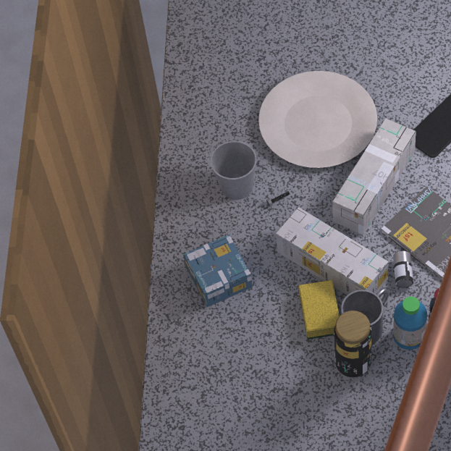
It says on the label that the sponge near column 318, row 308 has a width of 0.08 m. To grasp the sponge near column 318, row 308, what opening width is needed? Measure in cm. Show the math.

True span = 8.0 cm (given)
Answer: 8.0 cm
